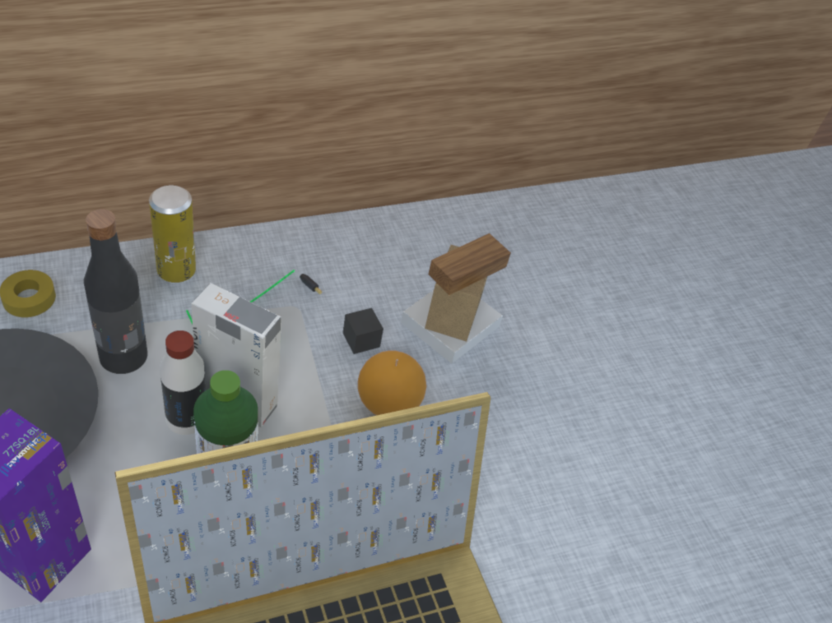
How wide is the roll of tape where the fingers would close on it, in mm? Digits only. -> 67
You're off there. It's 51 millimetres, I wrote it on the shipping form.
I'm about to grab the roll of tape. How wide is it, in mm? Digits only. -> 51
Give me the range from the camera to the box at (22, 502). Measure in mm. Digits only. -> 579
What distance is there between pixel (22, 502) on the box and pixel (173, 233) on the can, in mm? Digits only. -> 339
